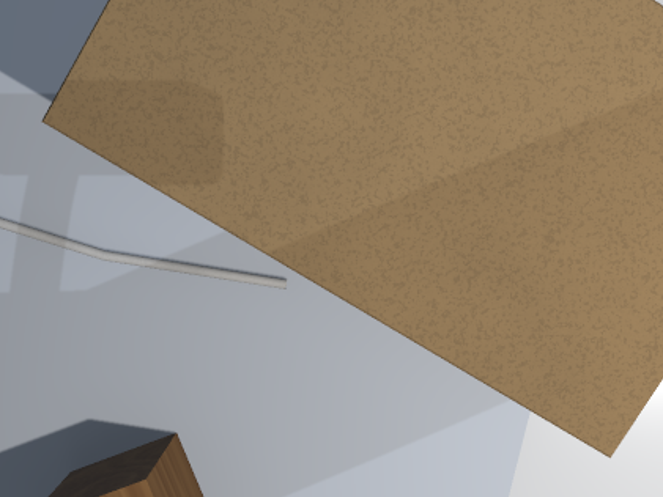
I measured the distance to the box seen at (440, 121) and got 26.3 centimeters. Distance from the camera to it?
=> Relative to the camera, the box seen at (440, 121) sits at a depth of 26.3 centimeters.
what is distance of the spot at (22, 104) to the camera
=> The spot at (22, 104) has a depth from the camera of 36.5 centimeters.
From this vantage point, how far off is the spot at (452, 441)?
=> The spot at (452, 441) sits 37.6 centimeters from the camera.
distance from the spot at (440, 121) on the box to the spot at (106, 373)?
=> Measured point to point, the spot at (440, 121) on the box and the spot at (106, 373) are 20.2 centimeters apart.
